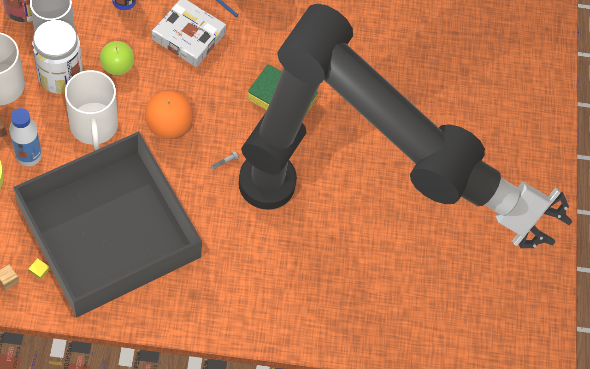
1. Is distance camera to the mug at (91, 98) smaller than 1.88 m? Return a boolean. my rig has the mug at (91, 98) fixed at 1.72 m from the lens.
True
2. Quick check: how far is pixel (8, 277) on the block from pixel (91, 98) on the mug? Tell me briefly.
0.29 m
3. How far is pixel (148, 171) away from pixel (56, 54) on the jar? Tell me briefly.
Straight line: 0.2 m.
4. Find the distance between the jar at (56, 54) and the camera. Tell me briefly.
1.65 m from the camera.
